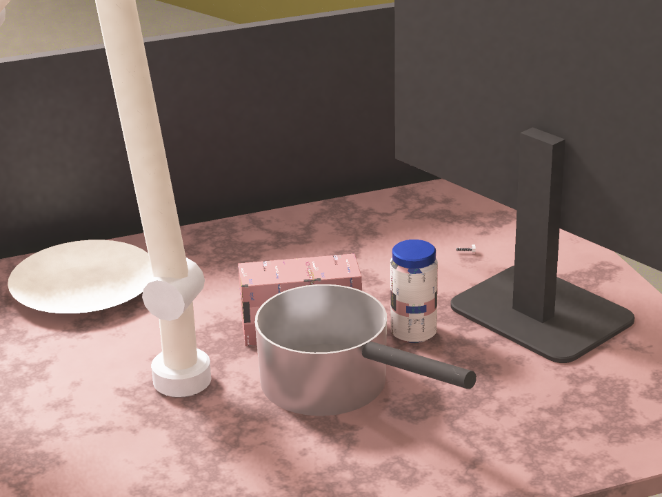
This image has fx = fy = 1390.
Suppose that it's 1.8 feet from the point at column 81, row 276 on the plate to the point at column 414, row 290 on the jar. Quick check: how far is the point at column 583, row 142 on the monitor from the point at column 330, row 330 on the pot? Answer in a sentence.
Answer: The straight-line distance between the point at column 583, row 142 on the monitor and the point at column 330, row 330 on the pot is 1.4 feet.
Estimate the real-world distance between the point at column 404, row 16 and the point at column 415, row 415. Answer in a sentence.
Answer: A string stretched from the point at column 404, row 16 to the point at column 415, row 415 would measure 1.9 feet.
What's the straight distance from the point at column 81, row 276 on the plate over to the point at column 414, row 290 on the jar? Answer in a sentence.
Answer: The vector from the point at column 81, row 276 on the plate to the point at column 414, row 290 on the jar has a length of 1.8 feet.
